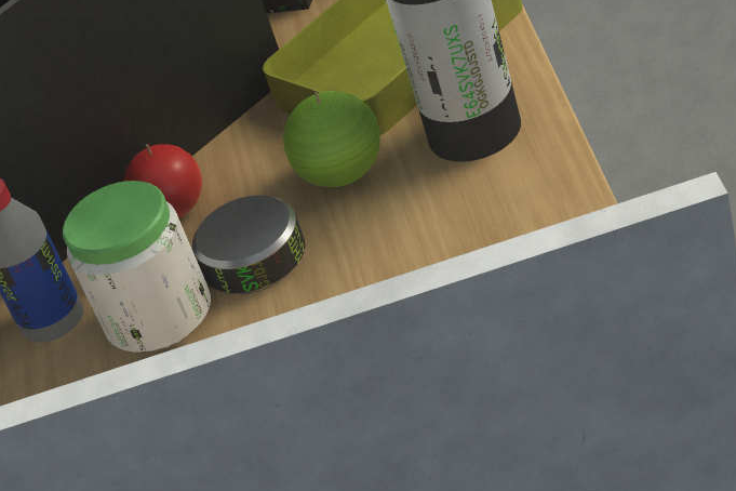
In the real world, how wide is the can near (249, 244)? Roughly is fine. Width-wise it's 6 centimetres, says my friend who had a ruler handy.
6 centimetres.
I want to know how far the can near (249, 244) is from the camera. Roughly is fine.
About 102 centimetres.
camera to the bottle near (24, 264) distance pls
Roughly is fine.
About 102 centimetres.
